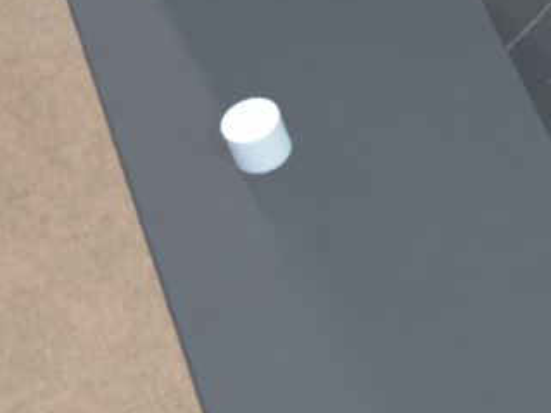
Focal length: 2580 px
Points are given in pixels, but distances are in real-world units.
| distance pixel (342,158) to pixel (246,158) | 37 mm |
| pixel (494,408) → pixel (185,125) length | 207 mm |
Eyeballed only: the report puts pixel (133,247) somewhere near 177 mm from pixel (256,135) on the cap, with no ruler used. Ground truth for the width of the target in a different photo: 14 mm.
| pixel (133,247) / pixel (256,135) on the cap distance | 881 mm |
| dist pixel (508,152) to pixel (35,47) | 1116 mm |
